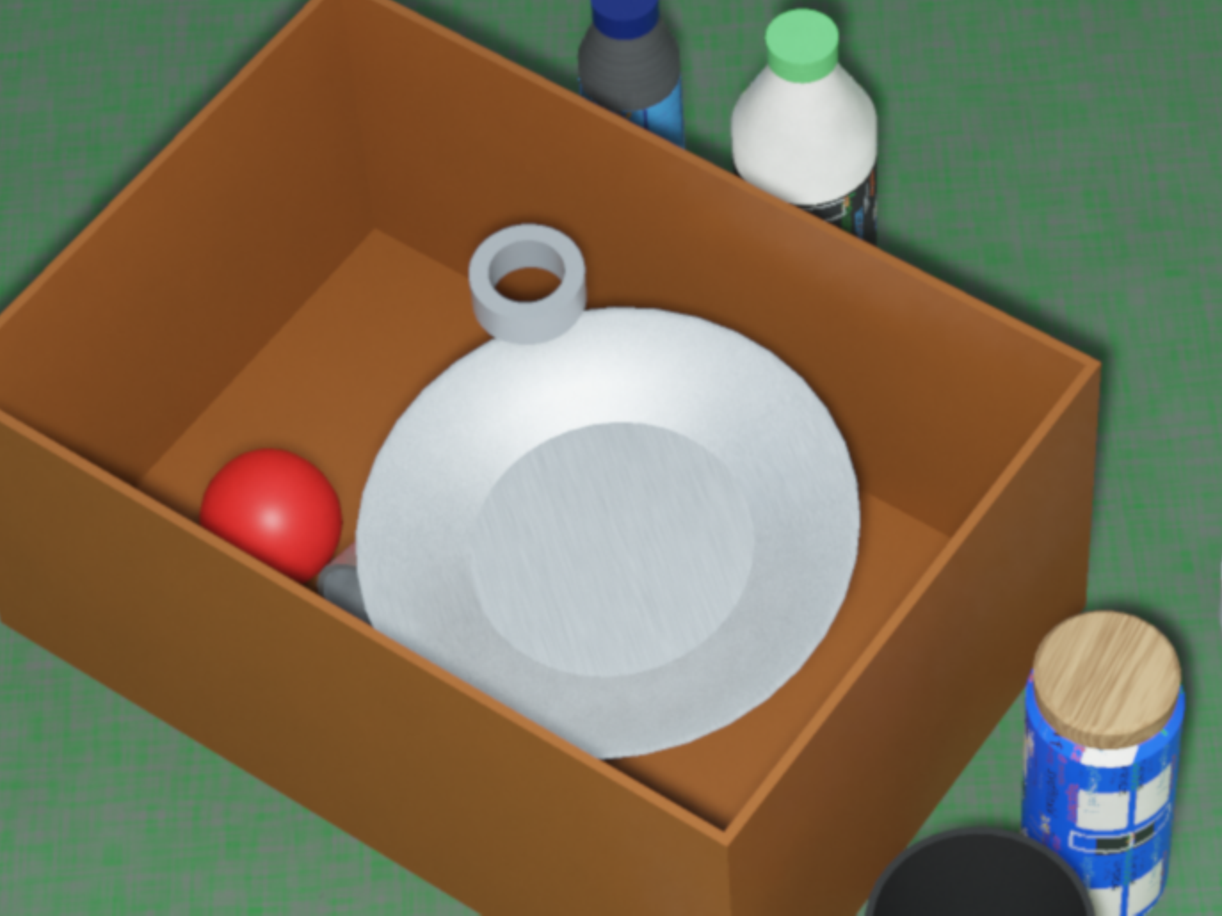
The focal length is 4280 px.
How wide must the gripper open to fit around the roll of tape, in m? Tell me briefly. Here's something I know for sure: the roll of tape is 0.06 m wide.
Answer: 0.06 m
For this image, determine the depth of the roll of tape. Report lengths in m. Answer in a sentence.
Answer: The depth is 2.24 m.
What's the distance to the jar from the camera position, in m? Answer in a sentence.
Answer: The depth is 2.06 m.
